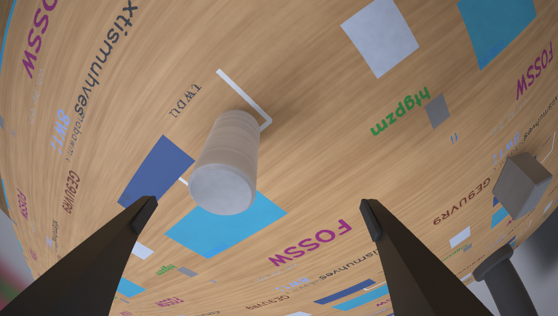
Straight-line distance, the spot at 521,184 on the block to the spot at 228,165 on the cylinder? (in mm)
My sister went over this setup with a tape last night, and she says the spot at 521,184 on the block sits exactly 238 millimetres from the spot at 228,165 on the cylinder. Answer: It comes to 238 millimetres.
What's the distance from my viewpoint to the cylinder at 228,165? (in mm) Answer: The camera is 70 millimetres from the cylinder at 228,165.
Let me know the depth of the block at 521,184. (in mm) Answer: It's 116 millimetres away.
